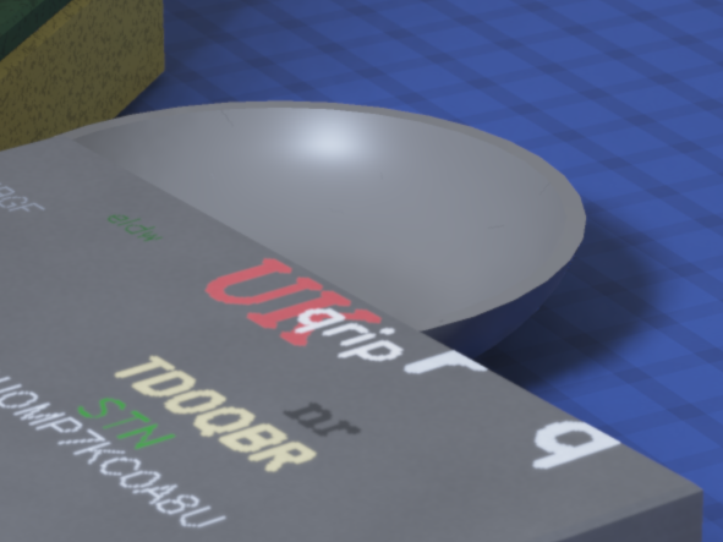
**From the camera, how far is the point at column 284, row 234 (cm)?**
65.8 cm.

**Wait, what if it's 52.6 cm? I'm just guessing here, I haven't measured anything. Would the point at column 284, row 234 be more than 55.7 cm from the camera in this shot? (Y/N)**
Y.

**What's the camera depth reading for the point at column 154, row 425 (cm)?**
45.8 cm.

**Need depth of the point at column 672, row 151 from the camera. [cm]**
70.5 cm.

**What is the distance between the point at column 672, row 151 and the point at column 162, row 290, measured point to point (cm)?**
22.8 cm.

